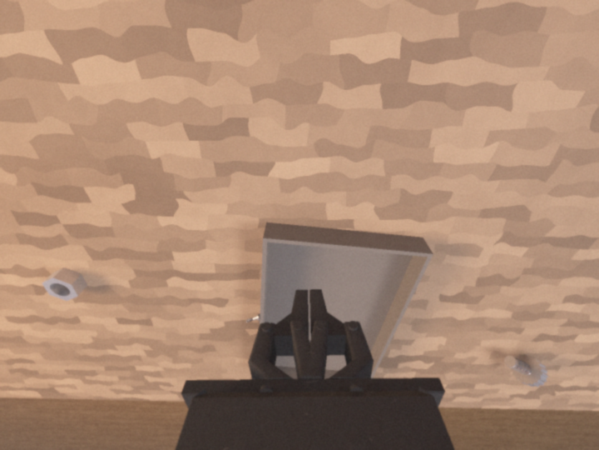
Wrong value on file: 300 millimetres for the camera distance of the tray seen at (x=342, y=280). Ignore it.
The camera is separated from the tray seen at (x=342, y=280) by 308 millimetres.
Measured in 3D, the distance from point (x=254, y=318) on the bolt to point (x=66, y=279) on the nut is 213 millimetres.
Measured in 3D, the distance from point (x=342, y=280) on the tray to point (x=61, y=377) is 497 millimetres.
